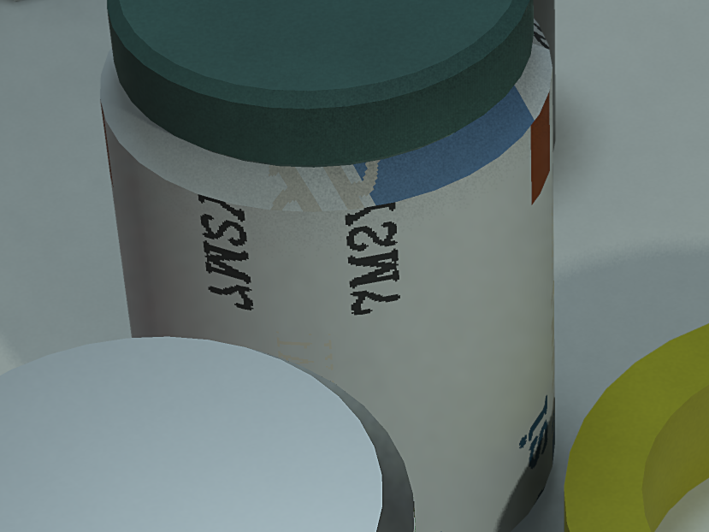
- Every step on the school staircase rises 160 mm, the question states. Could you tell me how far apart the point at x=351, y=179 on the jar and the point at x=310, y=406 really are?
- 71 mm.
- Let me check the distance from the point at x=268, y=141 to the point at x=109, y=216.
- 160 mm.
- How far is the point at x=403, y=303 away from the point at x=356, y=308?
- 8 mm.
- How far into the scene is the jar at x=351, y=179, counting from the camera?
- 454 mm.
